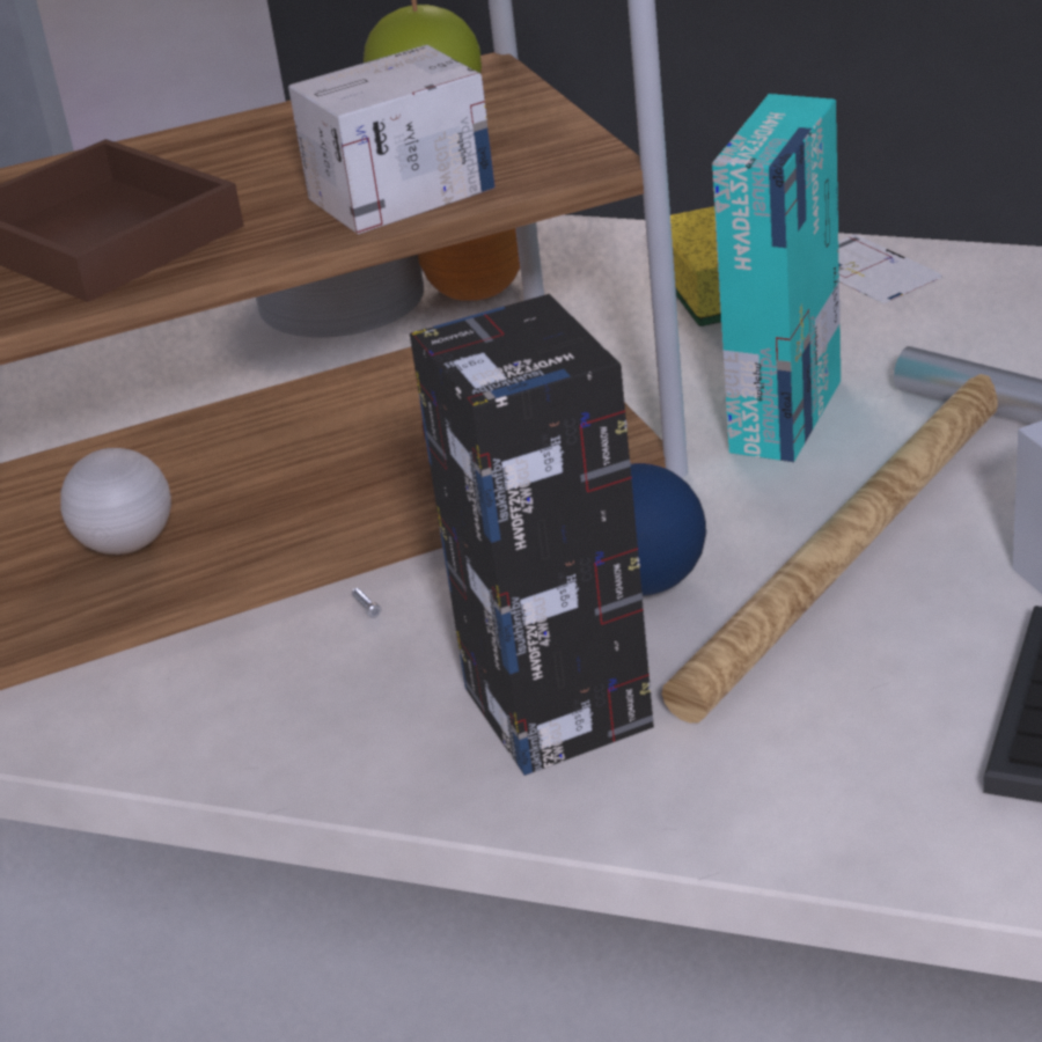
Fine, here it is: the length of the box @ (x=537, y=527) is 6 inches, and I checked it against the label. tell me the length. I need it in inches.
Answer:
According to the information above, 6 inches.
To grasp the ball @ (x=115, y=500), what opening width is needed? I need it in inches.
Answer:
1.6 inches
